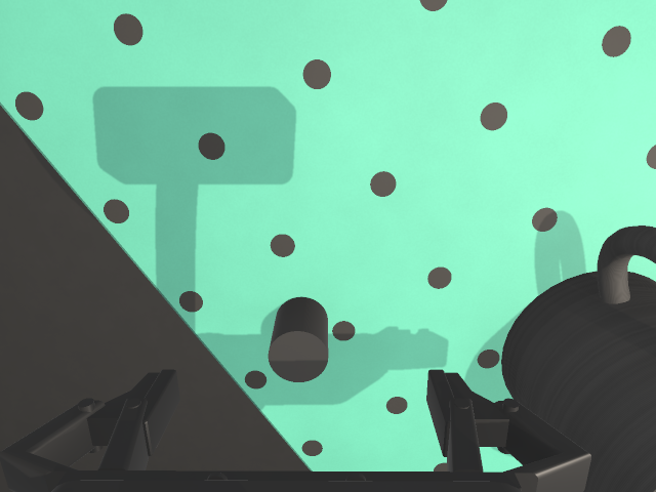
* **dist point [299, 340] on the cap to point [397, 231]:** 60 mm
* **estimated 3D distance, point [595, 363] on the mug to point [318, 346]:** 97 mm
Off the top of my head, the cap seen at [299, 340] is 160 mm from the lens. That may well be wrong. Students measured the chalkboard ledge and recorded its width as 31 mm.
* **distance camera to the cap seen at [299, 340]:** 175 mm
